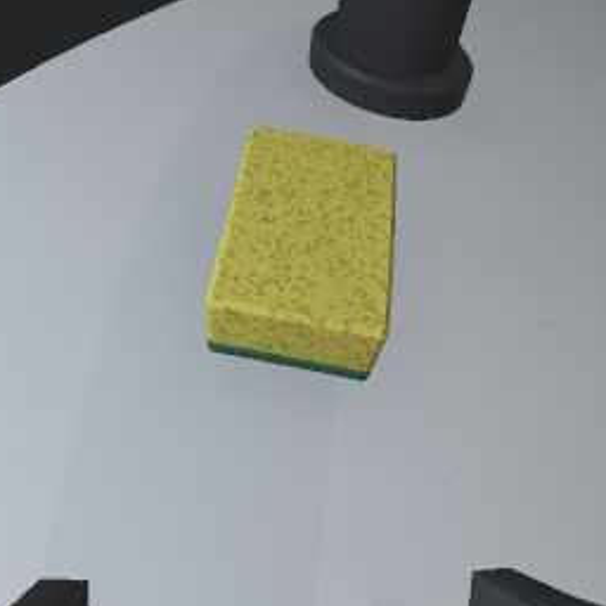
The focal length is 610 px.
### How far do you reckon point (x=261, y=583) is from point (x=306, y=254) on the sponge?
Just about 10.9 centimetres.

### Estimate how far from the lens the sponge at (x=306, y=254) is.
Its depth is about 20.7 centimetres.

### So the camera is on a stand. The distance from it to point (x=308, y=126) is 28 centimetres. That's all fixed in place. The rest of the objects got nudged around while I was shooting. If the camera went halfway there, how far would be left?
It works out to 14 centimetres.

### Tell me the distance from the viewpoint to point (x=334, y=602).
The depth is 16.5 centimetres.

